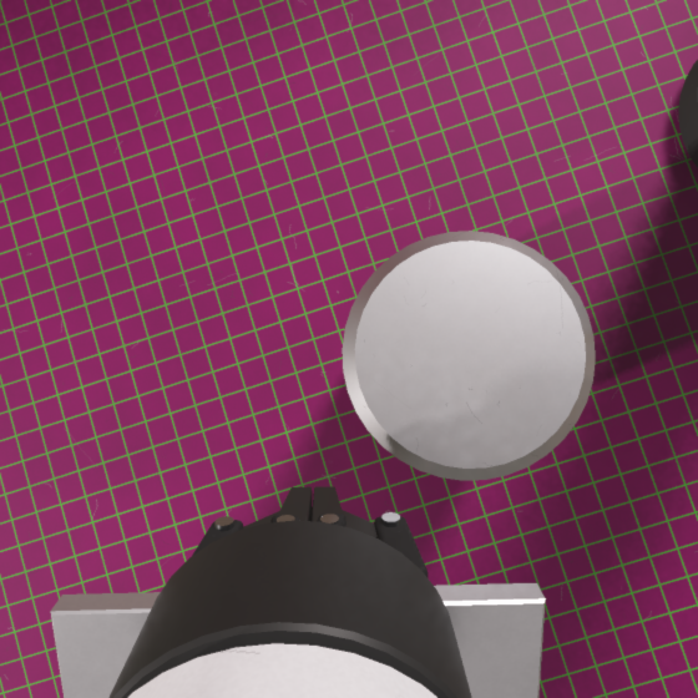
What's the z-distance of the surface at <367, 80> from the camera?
290 mm

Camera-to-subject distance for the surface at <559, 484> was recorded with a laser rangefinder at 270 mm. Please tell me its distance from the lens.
270 mm

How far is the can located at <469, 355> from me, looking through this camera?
168 mm

